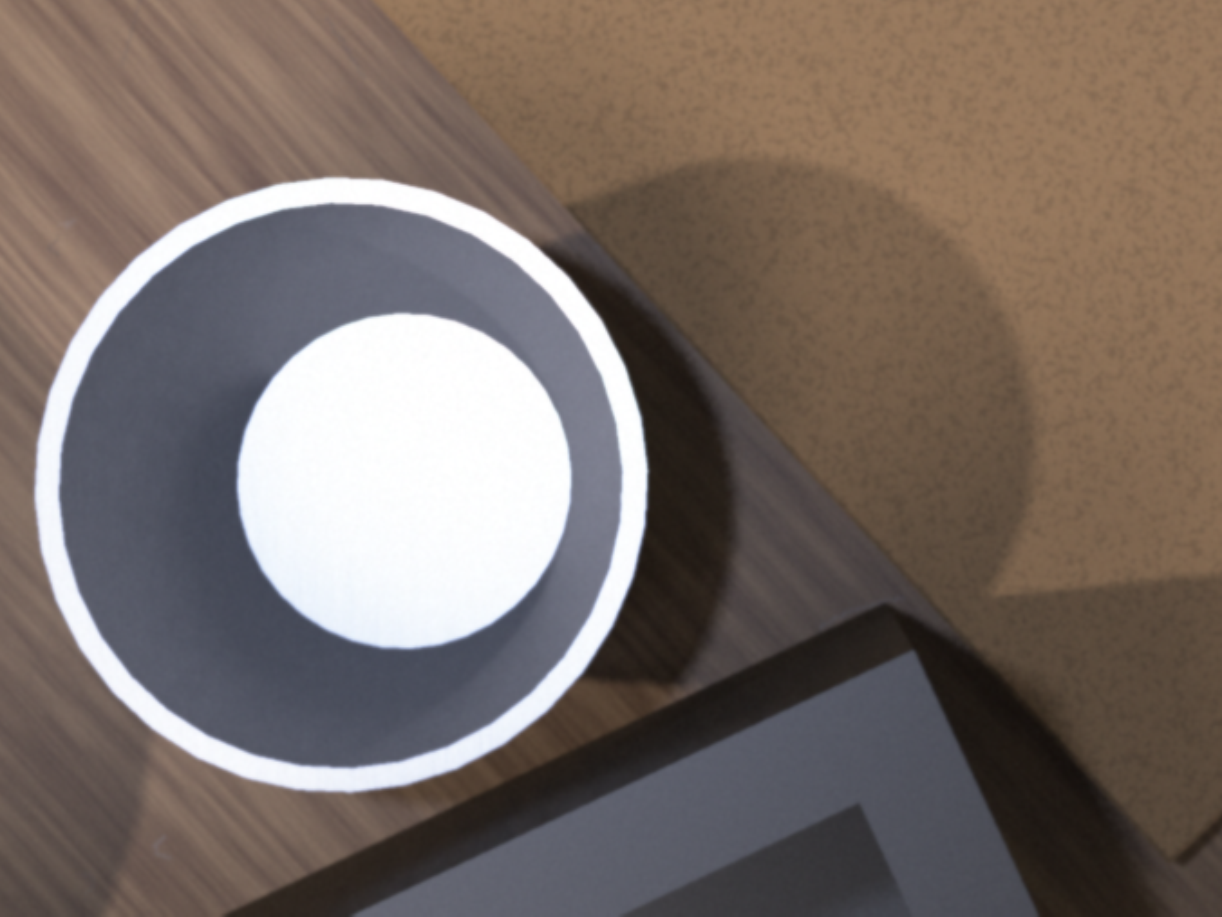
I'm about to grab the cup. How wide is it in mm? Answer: About 84 millimeters
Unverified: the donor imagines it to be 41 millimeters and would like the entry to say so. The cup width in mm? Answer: About 84 millimeters
